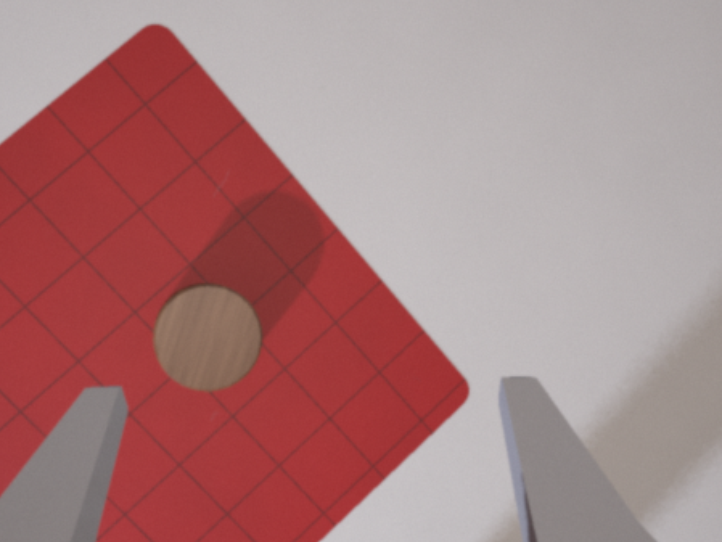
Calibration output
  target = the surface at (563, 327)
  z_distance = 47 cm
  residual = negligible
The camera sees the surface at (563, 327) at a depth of 47 cm.
